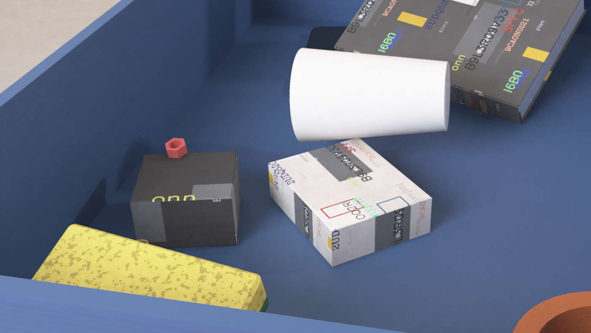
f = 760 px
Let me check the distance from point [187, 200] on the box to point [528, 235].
around 215 millimetres
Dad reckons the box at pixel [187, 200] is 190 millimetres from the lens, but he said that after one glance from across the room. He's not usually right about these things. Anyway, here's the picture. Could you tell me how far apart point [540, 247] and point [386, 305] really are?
around 112 millimetres
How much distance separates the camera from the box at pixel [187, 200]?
around 468 millimetres
